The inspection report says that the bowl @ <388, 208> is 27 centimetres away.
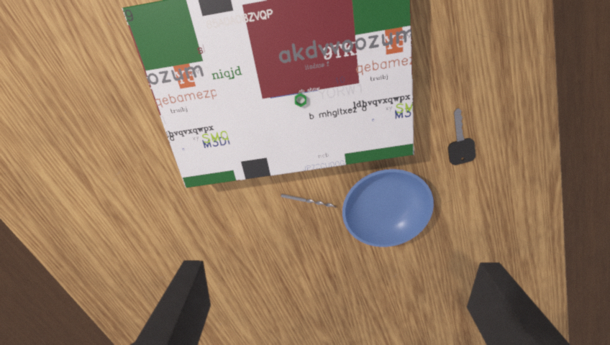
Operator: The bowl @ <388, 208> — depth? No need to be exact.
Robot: 27 centimetres from the camera.
